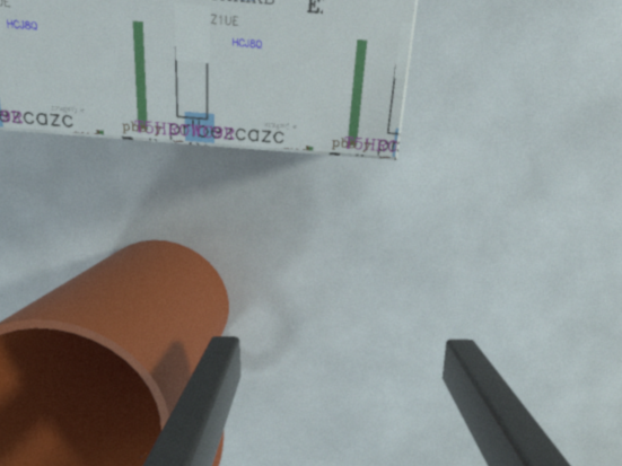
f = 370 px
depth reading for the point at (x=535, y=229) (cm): 20.2
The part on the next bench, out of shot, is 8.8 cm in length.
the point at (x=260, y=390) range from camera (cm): 23.1
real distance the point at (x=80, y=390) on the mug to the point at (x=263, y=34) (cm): 18.3
